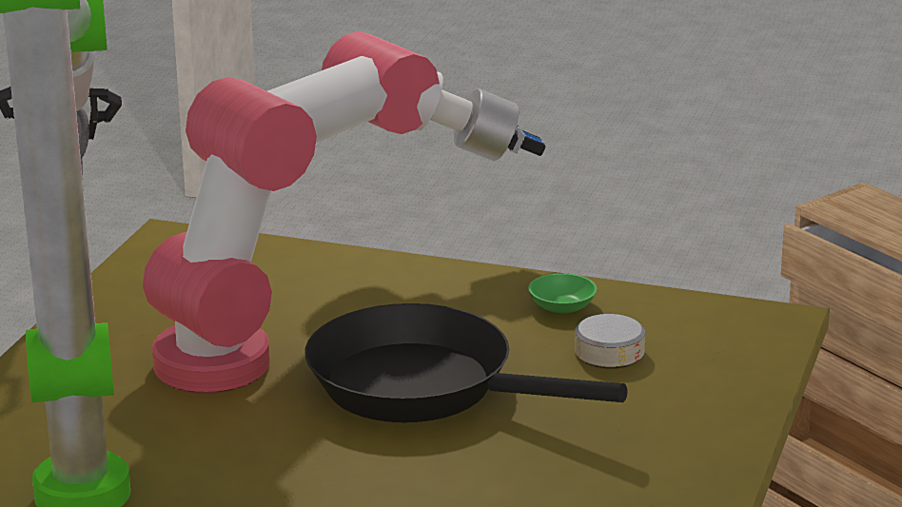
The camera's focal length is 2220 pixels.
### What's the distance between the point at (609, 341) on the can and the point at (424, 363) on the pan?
Just about 0.7 ft.

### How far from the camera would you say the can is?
It's about 8.7 ft away.

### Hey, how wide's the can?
Around 0.3 ft across.

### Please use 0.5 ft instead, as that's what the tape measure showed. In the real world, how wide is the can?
No need to estimate: it's 0.5 ft.

